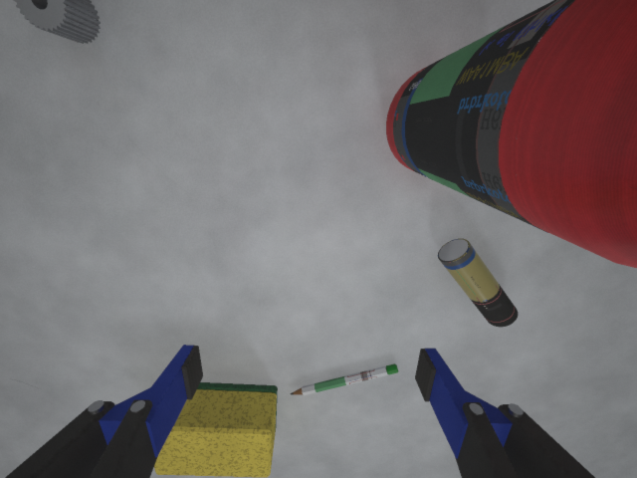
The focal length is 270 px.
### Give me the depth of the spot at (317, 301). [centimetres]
roughly 19.8 cm

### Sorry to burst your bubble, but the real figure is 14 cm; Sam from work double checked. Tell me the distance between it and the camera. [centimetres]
14 cm

